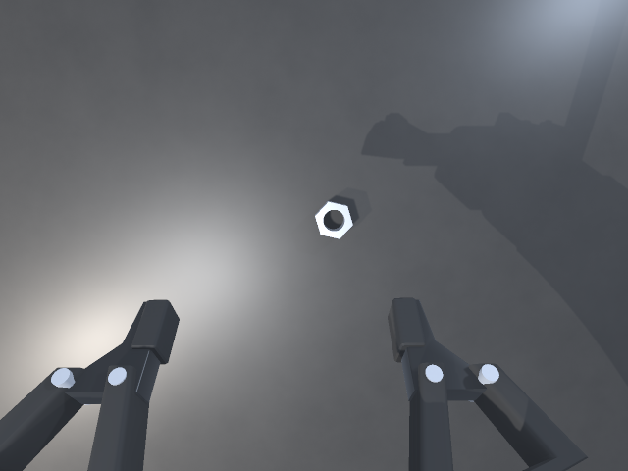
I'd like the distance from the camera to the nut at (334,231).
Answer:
344 mm
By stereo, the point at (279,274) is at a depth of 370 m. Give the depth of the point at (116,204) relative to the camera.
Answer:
357 mm
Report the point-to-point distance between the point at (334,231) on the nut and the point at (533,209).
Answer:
199 mm
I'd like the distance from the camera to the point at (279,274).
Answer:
I think there's been a mix-up: it looks like 367 mm, not 370 m.
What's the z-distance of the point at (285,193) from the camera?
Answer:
355 mm
